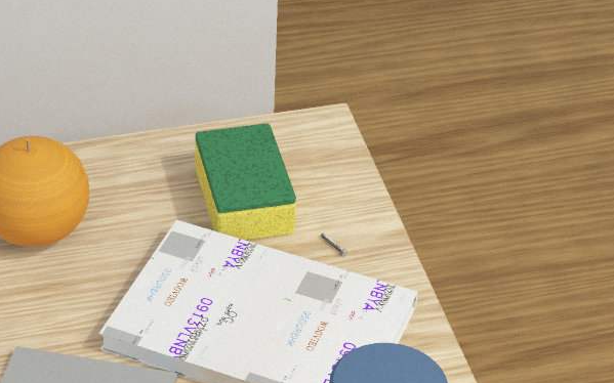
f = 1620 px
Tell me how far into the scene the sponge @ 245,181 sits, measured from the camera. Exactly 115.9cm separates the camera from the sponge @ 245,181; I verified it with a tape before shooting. 115.9cm
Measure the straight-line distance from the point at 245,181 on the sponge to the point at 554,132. about 121cm
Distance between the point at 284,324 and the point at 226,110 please about 54.4cm
